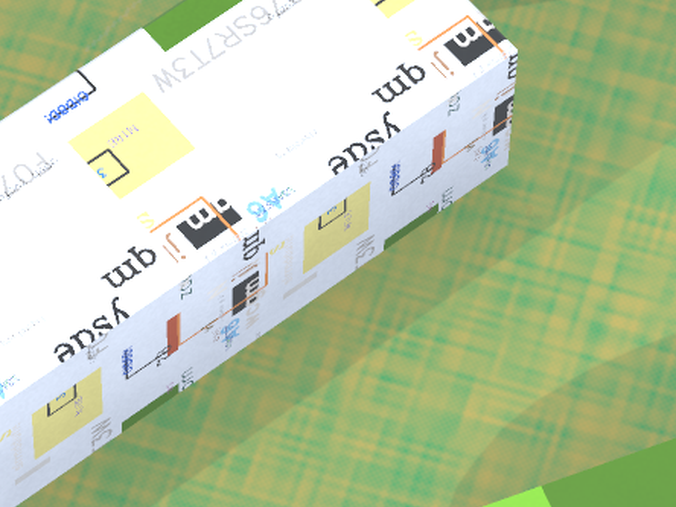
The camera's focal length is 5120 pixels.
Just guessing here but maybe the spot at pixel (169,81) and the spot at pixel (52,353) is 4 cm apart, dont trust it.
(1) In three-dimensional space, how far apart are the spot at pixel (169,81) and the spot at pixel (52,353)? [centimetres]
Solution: 5.3
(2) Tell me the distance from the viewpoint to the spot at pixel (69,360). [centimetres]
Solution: 79.6
